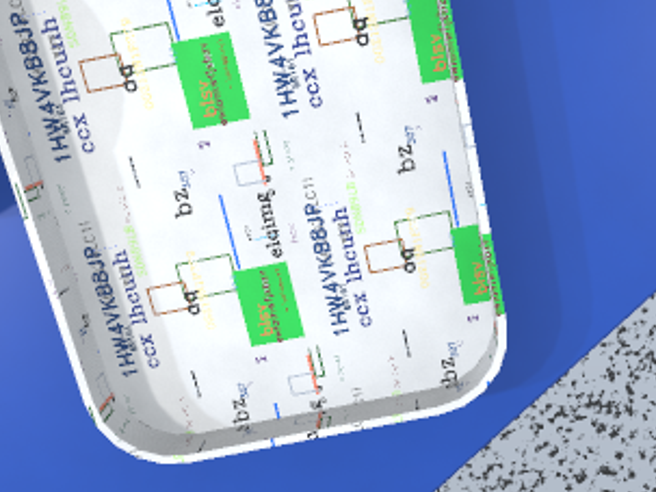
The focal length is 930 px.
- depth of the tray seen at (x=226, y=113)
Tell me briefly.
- Depth: 16.2 inches.
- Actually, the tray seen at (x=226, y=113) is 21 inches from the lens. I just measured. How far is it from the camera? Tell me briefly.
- Depth: 21 inches.
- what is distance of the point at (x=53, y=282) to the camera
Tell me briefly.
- That's 20.8 inches.
